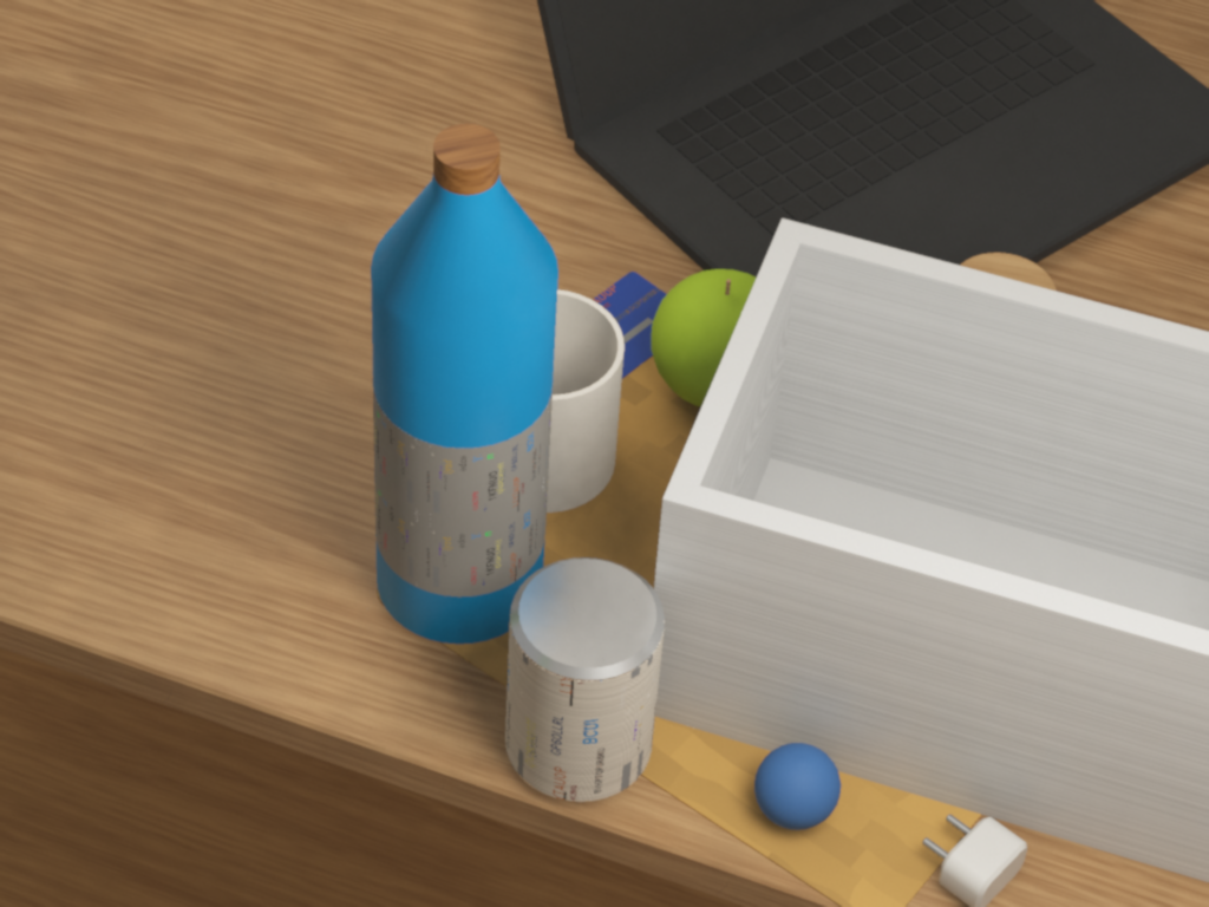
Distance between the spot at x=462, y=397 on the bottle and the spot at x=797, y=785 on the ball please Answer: Approximately 0.25 metres
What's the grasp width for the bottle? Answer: Approximately 0.09 metres
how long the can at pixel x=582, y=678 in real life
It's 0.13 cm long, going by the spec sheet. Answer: I think there's been a mix-up: it looks like 0.13 metres, not 0.13 cm.
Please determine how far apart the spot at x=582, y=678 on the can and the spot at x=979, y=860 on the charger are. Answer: Approximately 0.22 metres
